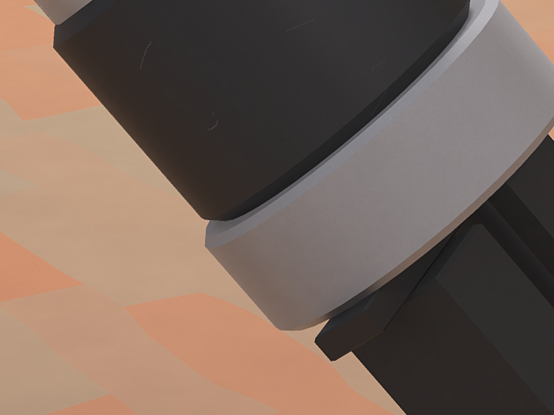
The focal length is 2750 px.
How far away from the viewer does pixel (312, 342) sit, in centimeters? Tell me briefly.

Maybe 110.7 centimeters.

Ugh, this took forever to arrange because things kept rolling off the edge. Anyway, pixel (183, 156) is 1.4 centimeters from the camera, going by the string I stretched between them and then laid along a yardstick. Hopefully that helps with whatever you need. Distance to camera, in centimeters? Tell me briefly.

It looks closer to 53.4 centimeters, so I'd double-check that 1.4 centimeters.

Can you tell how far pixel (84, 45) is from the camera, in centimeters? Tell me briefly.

Maybe 53.1 centimeters.

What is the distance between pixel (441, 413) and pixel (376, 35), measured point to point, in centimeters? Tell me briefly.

It comes to 7.9 centimeters.

